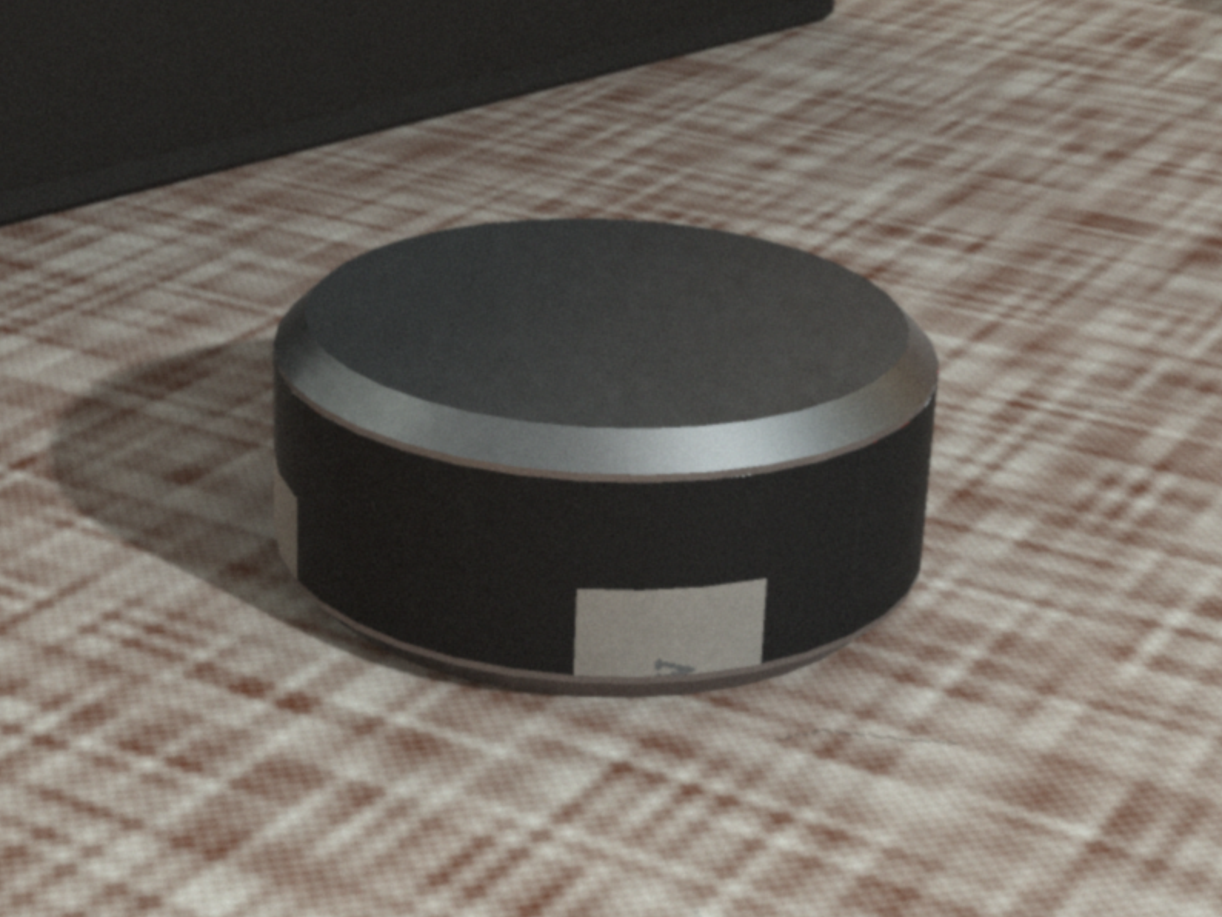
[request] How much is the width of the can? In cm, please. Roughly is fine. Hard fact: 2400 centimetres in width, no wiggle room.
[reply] I think there's been a mix-up: it looks like 8 centimetres, not 2400 centimetres.
